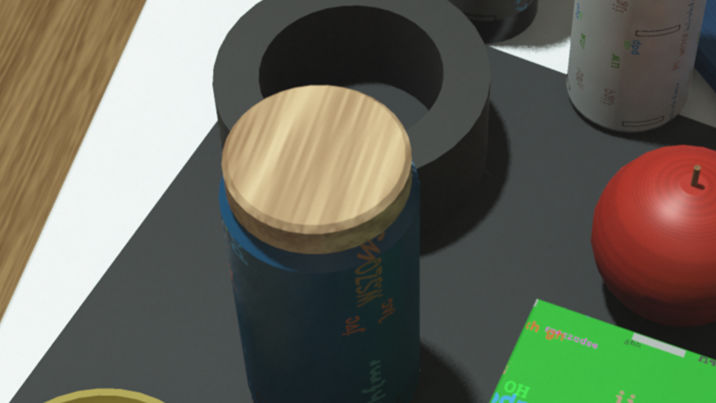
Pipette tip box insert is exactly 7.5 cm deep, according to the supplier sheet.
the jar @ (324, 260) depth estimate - 54 cm
